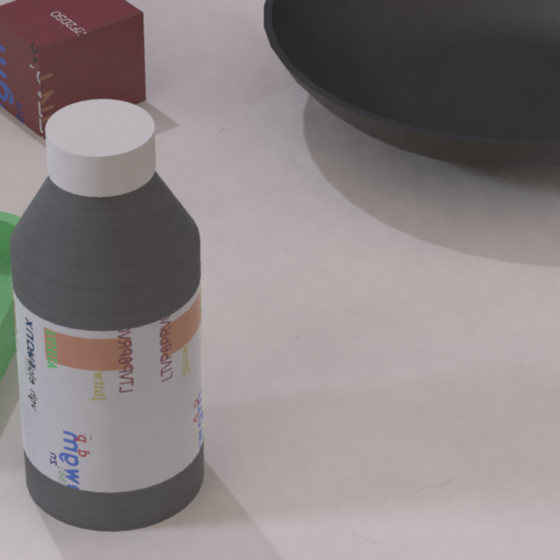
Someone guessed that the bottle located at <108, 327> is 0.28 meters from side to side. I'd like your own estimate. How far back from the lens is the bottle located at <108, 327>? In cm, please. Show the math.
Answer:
Real size ~ 5.3 cm
Edge pixels: (14, 317), (201, 312)
Apparent size = sqrt((201 - 14)**2 + (317 - 312)**2) = 187 px
Focal length ~ 2540 px
Depth = focal length * real size / apparent size = 2540 * 5.3 / 187 = 72.0 cm
